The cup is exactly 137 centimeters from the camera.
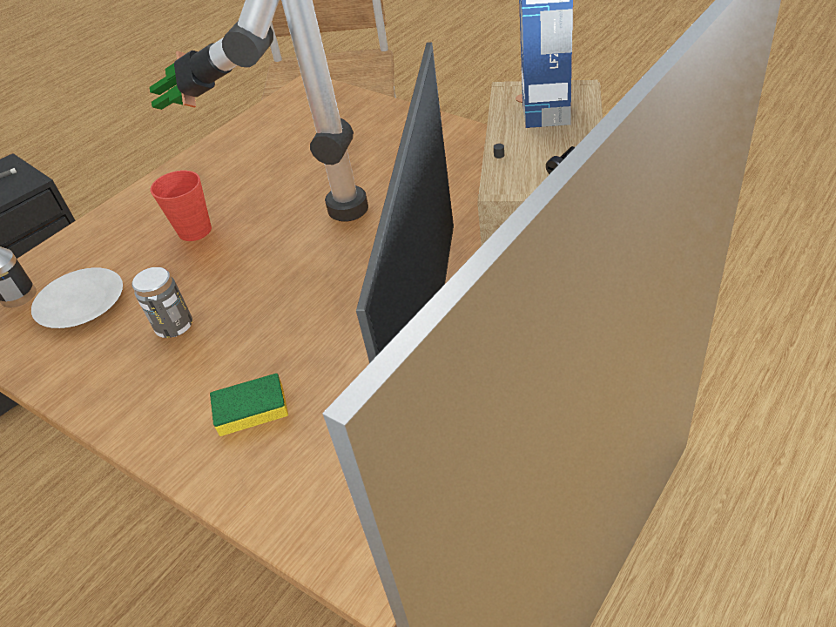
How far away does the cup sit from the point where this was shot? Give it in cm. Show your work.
Distance = 137.0 cm (given)
So the depth is 137.0 cm.
